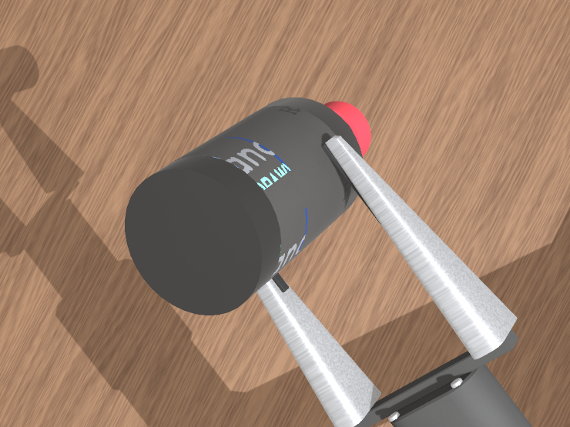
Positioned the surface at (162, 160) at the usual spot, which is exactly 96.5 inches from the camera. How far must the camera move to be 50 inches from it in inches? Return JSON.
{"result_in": 46.5}
